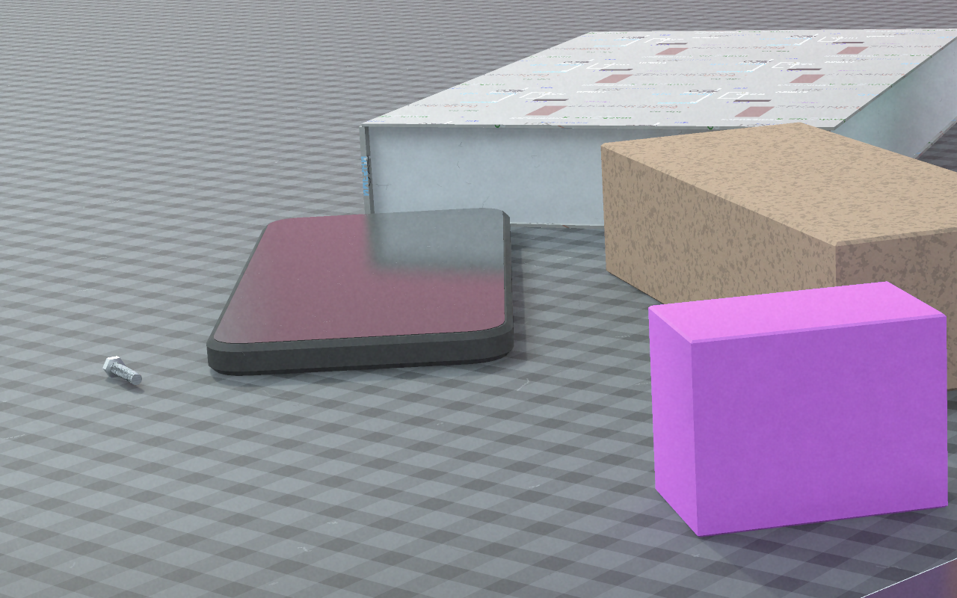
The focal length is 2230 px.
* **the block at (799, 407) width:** 57 millimetres.
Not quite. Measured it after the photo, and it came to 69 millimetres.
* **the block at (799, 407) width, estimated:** 69 millimetres.
